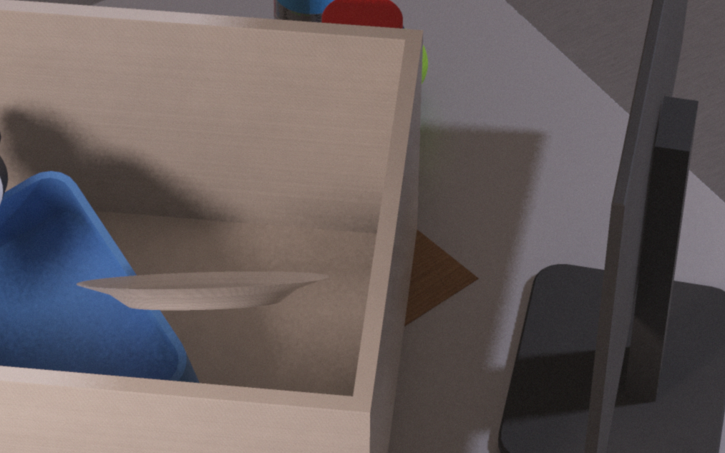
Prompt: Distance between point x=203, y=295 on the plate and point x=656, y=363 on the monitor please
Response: Point x=203, y=295 on the plate and point x=656, y=363 on the monitor are 39 cm apart.

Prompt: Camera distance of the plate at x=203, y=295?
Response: The distance between the lens and the plate at x=203, y=295 is 176 cm.

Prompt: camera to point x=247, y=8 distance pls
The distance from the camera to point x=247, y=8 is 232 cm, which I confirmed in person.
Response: The camera sees point x=247, y=8 at a depth of 232 cm.

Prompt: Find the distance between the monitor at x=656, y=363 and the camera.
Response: Seen from the camera, the monitor at x=656, y=363 lies at a depth of 193 cm.

